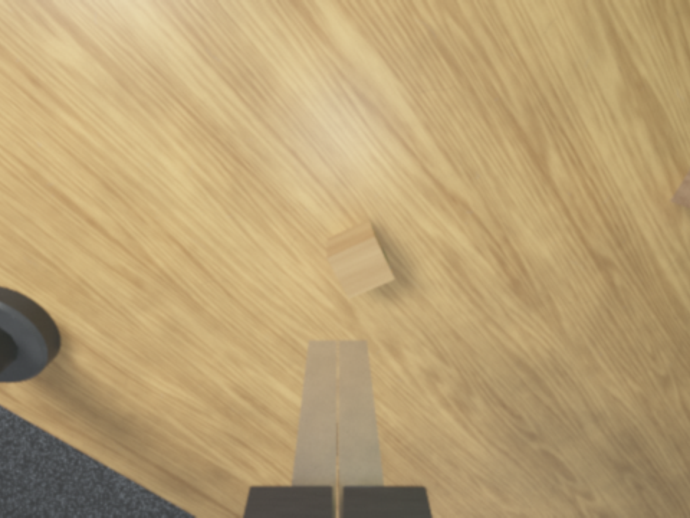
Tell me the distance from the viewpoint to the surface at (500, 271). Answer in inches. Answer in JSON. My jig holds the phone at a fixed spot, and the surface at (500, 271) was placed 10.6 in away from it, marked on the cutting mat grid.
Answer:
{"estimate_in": 10.6}
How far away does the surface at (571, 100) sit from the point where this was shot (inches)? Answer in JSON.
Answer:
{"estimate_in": 8.7}
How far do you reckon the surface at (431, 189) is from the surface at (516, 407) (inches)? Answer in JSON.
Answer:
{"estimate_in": 8.8}
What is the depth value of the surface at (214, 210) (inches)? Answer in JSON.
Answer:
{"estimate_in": 9.5}
